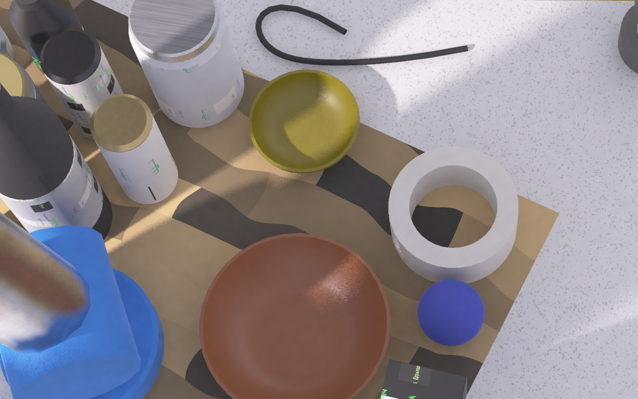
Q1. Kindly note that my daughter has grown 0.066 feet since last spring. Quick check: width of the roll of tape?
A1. 0.4 feet

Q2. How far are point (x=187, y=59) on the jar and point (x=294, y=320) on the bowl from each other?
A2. 0.8 feet

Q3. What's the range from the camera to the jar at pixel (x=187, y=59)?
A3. 4.3 feet

